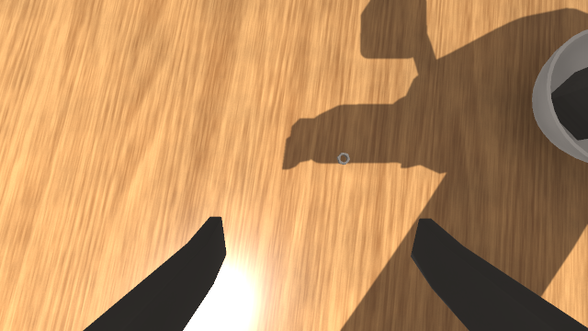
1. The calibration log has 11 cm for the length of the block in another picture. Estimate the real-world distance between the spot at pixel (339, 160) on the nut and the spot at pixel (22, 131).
approx 28.3 cm
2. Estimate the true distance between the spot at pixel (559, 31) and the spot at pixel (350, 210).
Estimated: 26.7 cm.
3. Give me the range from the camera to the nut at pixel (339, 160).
Roughly 19.1 cm from the viewpoint.
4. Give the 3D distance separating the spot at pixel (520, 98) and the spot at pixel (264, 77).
About 23.9 cm apart.
